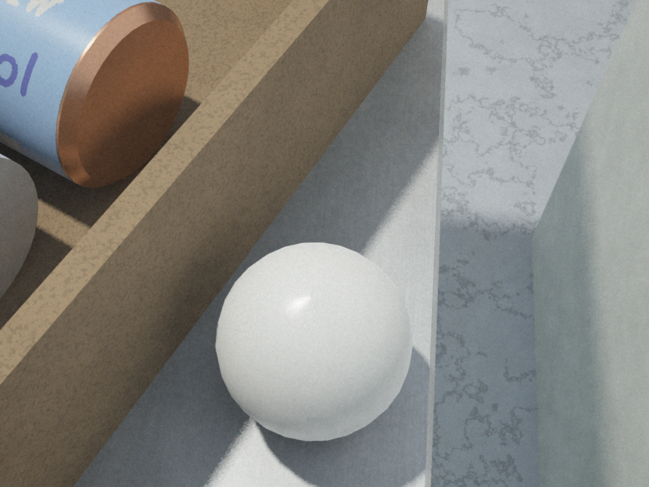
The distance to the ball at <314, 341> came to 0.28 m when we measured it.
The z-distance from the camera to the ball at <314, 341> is 0.28 m.
